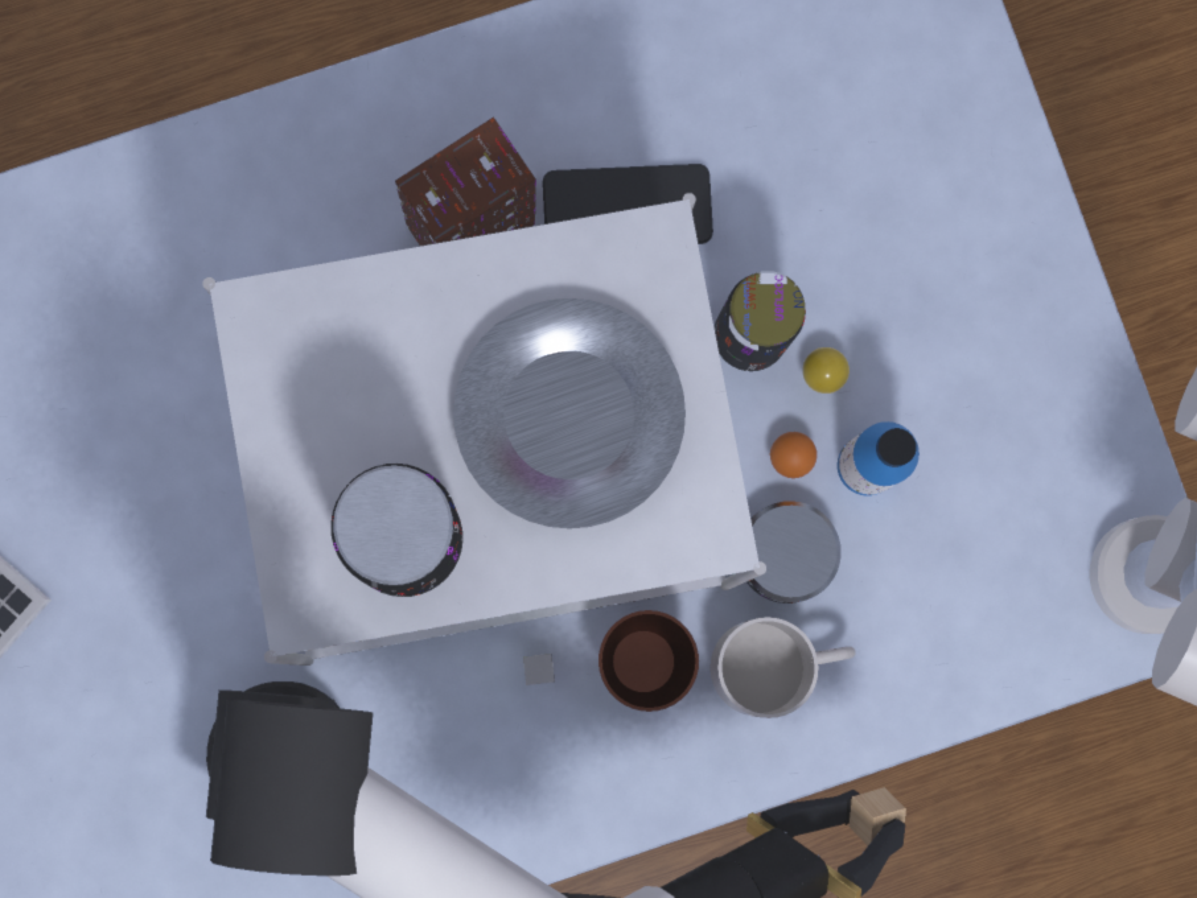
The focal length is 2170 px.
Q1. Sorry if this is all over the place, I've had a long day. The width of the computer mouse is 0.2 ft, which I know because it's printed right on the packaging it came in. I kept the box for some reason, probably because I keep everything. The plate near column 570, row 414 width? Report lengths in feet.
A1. 0.5 ft

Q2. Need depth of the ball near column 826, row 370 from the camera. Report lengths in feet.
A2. 6 ft

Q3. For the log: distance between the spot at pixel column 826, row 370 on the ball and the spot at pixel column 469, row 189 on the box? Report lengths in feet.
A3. 1.1 ft

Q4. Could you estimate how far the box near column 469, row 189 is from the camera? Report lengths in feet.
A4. 5.6 ft

